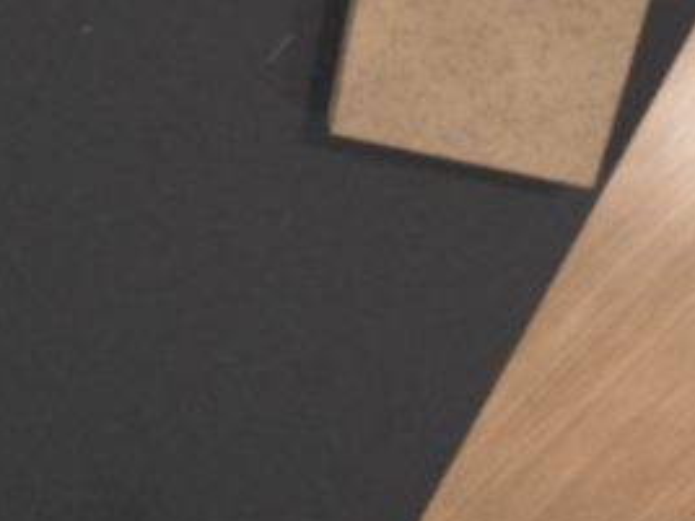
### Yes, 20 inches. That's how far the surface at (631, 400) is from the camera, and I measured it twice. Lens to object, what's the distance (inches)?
The stated value is 20 inches.

